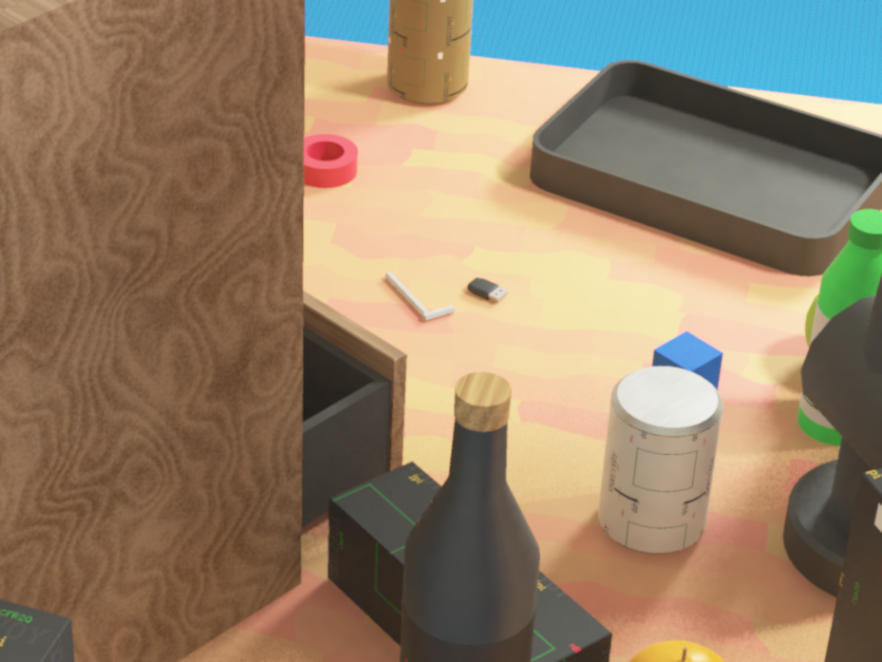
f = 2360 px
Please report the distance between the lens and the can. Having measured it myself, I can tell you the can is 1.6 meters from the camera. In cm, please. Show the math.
Depth = 160.0 cm (given)
So the depth is 160.0 cm.
